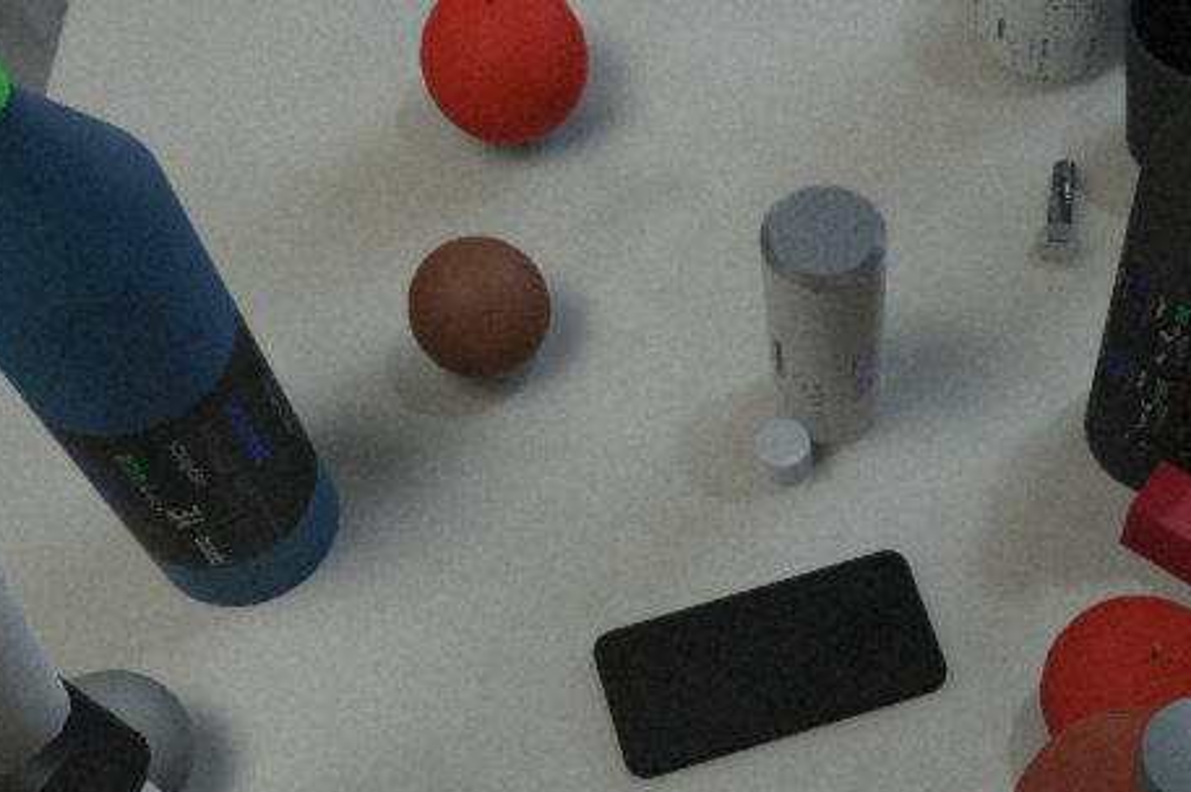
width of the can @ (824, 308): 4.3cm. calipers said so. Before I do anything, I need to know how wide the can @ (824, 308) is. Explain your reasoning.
Real span = 4.3 cm, as given
There's nothing to calculate: the width is 4.3 cm.
